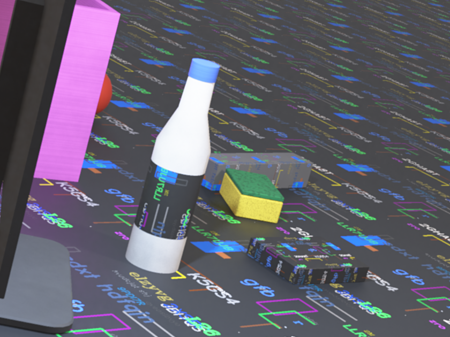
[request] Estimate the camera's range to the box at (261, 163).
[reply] 181.9 cm or so.
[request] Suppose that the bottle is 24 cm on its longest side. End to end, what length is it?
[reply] 24 cm, as you mentioned.
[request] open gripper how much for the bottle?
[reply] 6 cm
